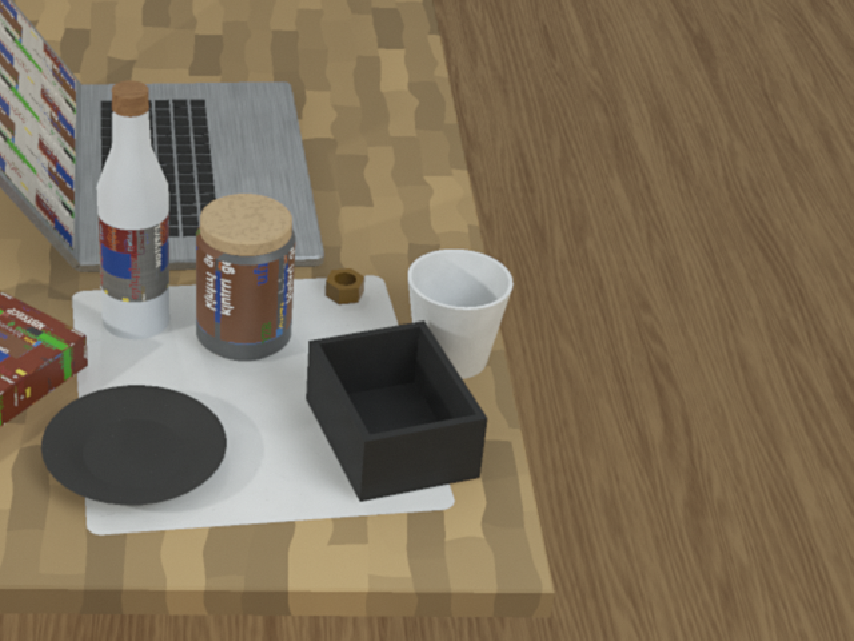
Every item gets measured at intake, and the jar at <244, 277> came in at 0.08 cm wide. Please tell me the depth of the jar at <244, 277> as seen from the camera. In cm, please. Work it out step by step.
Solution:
0.08 cm can't be right, so I'll go by the picture.
True size ~ 8.1 cm
Edges: (196, 277), (292, 277)
Size in pixels = 292 - 196 = 96 px
Focal length ~ 1680 px
Depth = focal length * true size / size in pixels = 1680 * 8.1 / 96 = 141.8 cm
